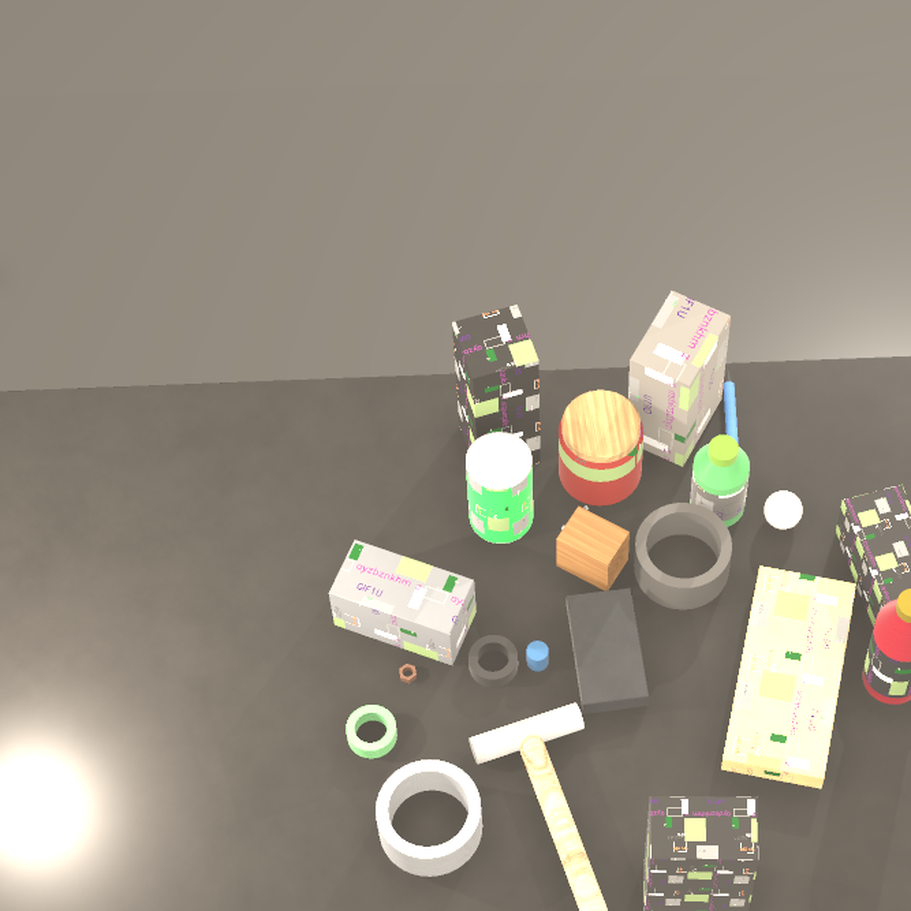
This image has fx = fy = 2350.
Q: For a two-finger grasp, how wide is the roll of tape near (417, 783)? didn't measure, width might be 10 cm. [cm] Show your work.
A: Distance ≈ 221.7 cm
Endpoints: (376, 818), (481, 818)
Apparent span = 481 - 376 = 105 px
Physical span = distance × apparent span / focal length = 221.7 × 105 / 2350 = 9.9 cm
